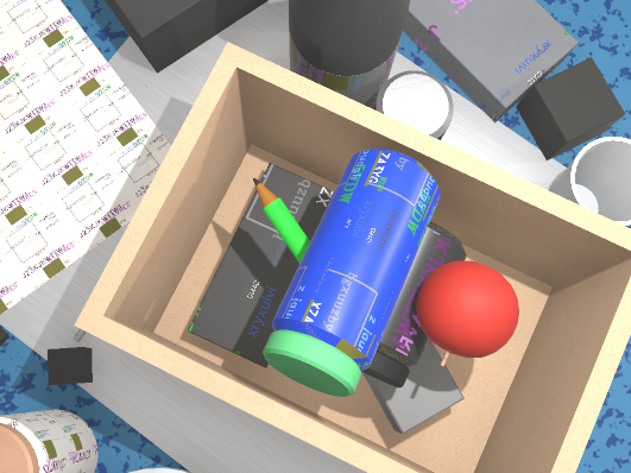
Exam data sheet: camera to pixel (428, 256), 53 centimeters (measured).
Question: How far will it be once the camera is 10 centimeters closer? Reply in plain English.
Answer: Going by the figure you gave, it's 43 centimeters.

